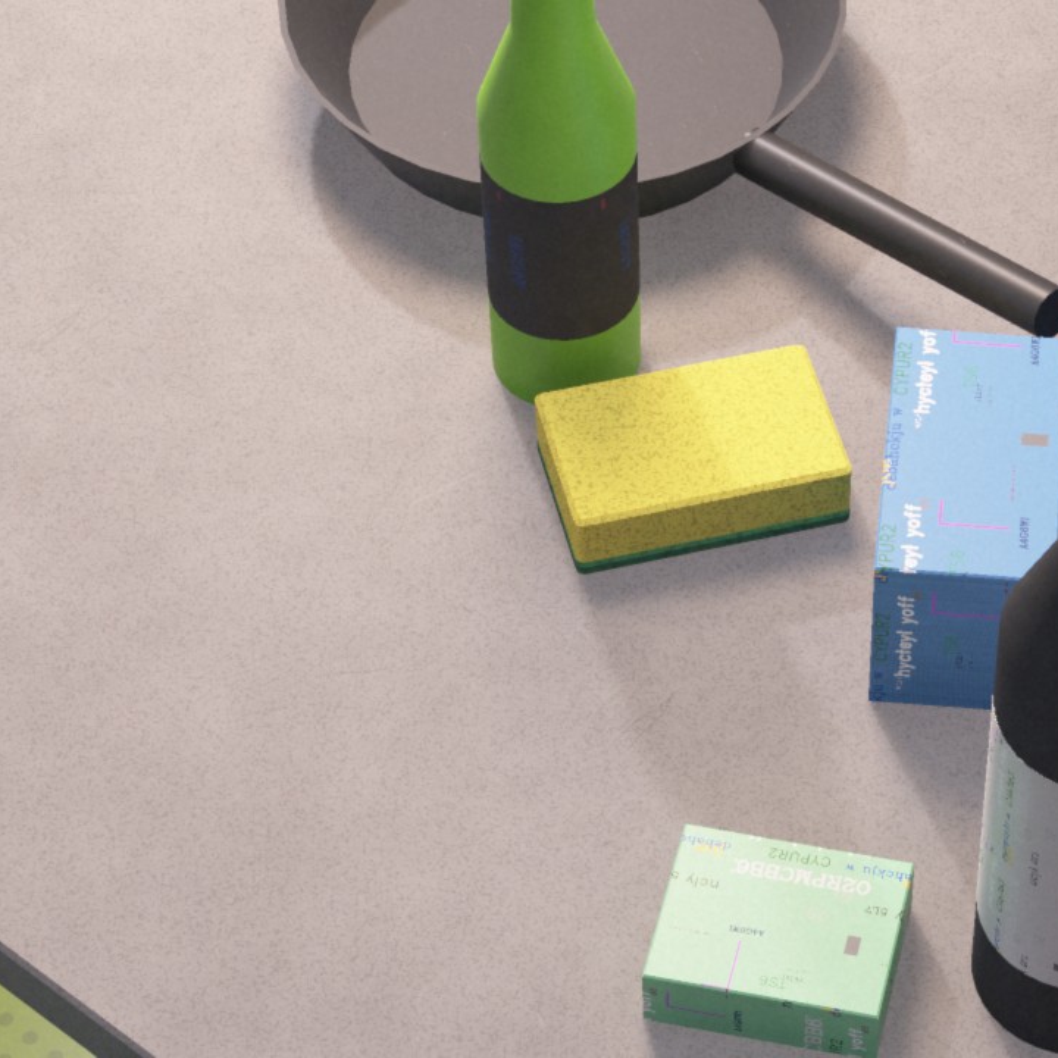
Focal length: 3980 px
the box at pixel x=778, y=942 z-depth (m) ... 1.39
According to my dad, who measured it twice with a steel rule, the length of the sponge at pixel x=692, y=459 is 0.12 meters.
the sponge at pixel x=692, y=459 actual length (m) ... 0.12
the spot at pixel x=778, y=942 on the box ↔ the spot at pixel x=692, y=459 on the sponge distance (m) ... 0.24
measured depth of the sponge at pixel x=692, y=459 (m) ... 1.62
